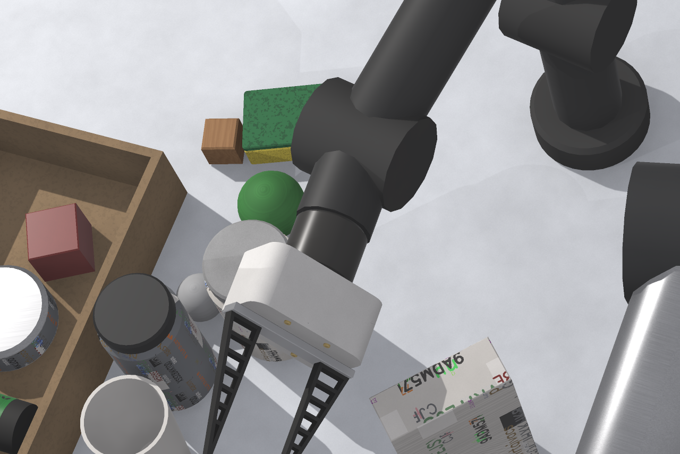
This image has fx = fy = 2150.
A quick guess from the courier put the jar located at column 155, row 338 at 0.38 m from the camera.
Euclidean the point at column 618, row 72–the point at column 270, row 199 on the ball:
0.3 m
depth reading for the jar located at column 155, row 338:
1.63 m
